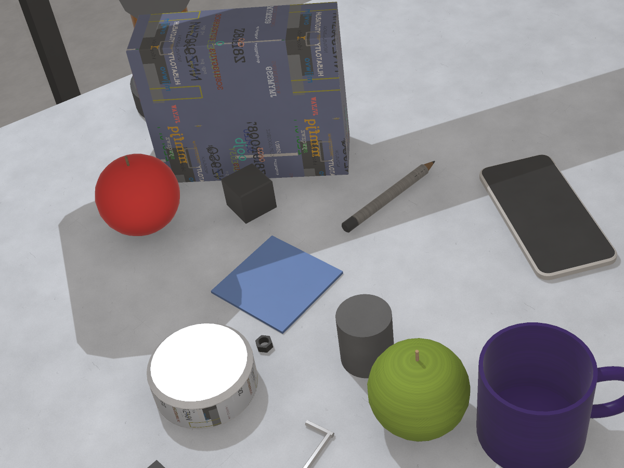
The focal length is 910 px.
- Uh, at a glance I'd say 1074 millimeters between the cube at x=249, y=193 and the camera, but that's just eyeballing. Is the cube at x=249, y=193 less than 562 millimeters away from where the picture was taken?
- no
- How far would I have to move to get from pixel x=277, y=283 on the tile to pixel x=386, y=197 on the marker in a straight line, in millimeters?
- ~141 millimeters
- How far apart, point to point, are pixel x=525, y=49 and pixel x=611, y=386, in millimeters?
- My estimate is 472 millimeters.
